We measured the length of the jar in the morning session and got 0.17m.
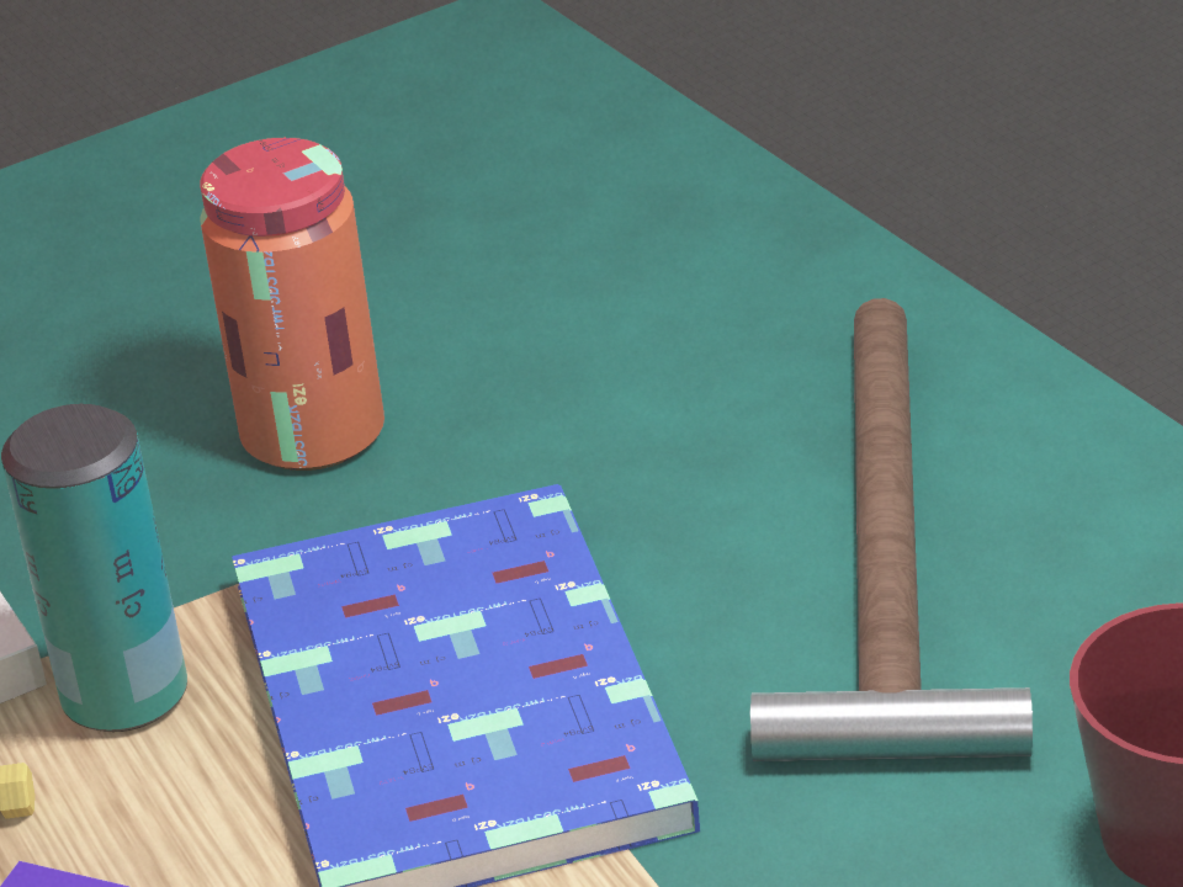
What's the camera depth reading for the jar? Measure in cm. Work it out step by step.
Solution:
Actual size ≈ 17.0 cm (your figure)
Opposite edges: (266, 140), (314, 468)
Size in pixels = sqrt((314 - 266)^2 + (468 - 140)^2) = 331 px
Focal length ≈ 2990 px
Distance = focal length * actual size / size in pixels = 2990 * 17.0 / 331 = 153.6 cm
